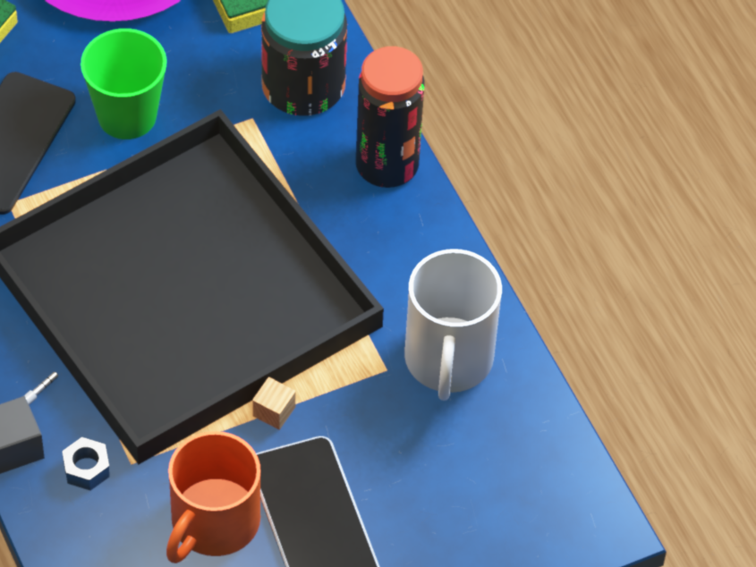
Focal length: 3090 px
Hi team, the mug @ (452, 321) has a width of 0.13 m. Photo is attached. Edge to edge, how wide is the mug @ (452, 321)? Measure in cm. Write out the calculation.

Actual size = 13.0 cm, as given
So the width is 13.0 cm.
